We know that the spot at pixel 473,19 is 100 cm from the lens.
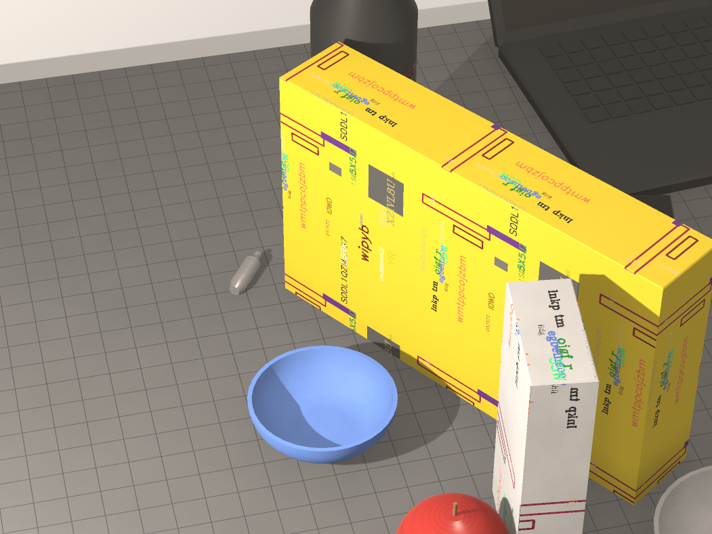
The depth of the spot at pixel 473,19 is 100 cm.
